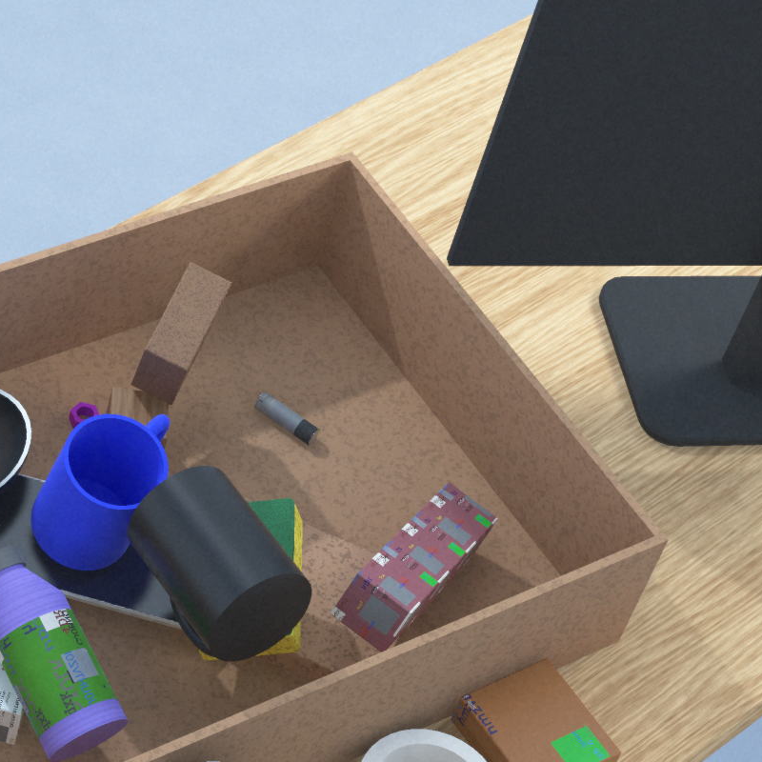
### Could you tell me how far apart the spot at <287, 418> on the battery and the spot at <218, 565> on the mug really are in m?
0.32

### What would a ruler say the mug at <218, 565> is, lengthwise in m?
0.13

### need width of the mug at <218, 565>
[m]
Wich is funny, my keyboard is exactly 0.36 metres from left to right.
0.08

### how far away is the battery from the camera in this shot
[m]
2.14

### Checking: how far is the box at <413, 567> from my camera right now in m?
1.98

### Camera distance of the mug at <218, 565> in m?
1.84

